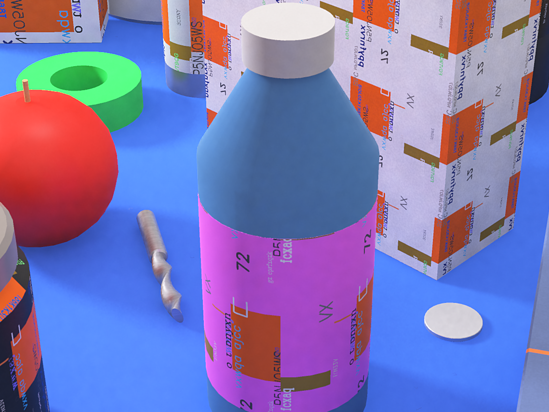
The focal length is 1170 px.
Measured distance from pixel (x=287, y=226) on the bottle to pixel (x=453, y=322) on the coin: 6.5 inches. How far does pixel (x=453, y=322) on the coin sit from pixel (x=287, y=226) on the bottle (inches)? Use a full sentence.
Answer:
A straight line from pixel (x=287, y=226) on the bottle to pixel (x=453, y=322) on the coin would be 6.5 inches long.
